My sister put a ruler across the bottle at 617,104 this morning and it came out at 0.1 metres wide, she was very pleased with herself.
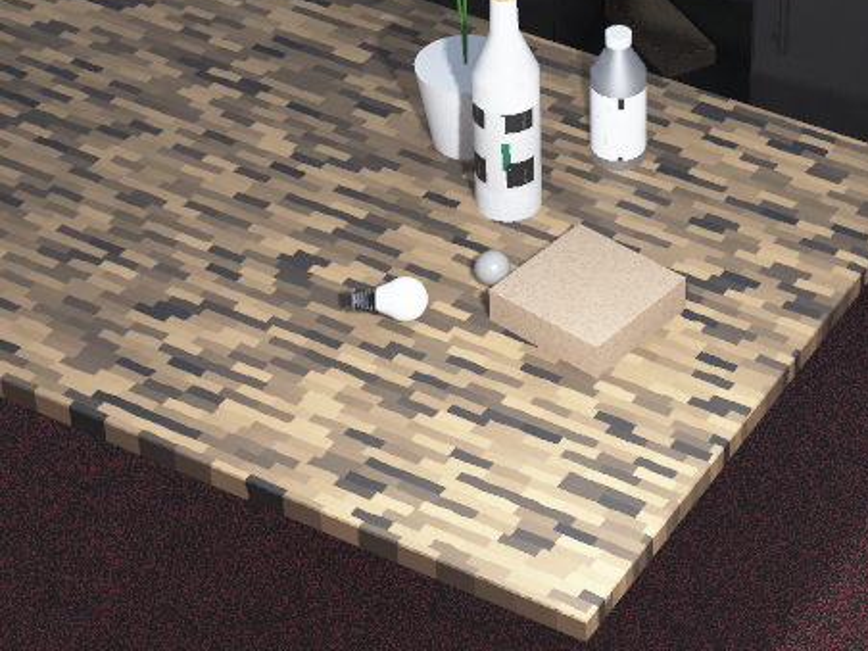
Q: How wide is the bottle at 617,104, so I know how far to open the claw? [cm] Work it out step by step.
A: Real size = 10.0 cm (your figure)
So the width is 10.0 cm.
